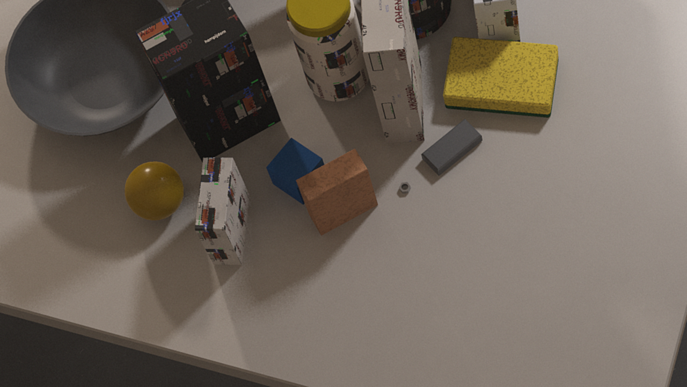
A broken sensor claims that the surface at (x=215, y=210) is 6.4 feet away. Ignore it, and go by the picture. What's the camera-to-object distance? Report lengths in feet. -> 5.5
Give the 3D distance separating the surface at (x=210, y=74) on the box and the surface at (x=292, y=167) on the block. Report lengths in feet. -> 0.4
